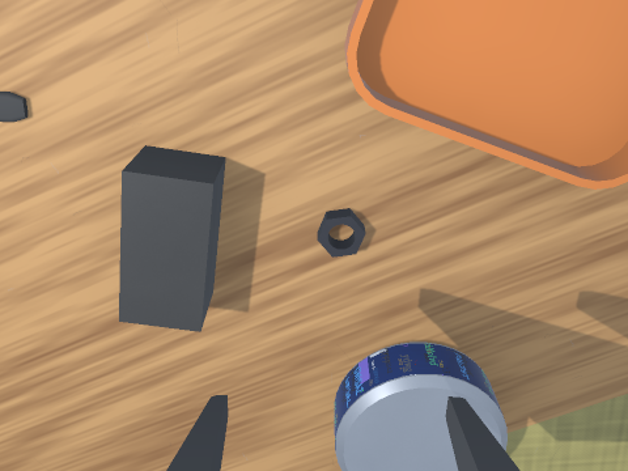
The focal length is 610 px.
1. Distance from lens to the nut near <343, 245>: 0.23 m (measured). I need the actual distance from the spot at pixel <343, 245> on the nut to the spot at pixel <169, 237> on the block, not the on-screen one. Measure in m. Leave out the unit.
0.065
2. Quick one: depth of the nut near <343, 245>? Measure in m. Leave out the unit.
0.23
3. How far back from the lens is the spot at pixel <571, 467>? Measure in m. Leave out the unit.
0.284
